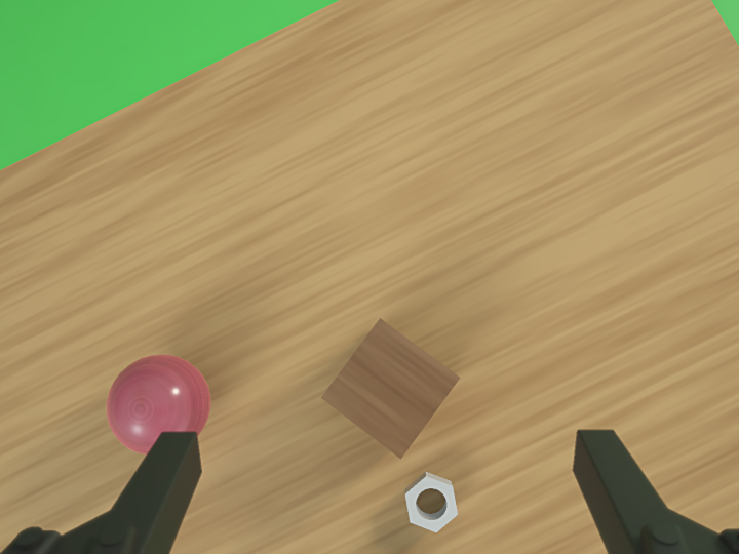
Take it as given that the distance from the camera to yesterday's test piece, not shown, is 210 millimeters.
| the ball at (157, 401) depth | 248 millimeters |
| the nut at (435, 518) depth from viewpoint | 268 millimeters |
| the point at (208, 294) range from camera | 290 millimeters |
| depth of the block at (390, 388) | 246 millimeters |
